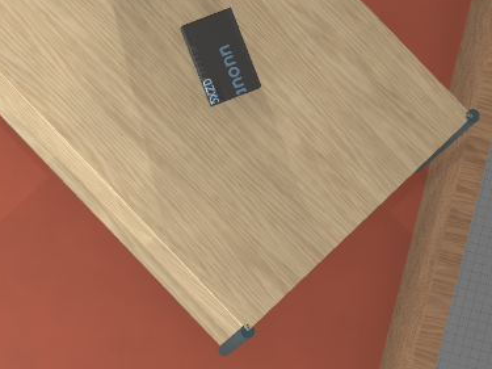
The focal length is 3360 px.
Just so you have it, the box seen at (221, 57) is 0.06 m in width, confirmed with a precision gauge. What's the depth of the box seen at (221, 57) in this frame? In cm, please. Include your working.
True size ≈ 6.0 cm (as stated)
Opposite edges: (196, 66), (246, 47)
Size in the image = sqrt((246 - 196)^2 + (66 - 47)^2) = 53 px
Distance = focal length * true size / size in the image = 3360 * 6.0 / 53 = 380.4 cm
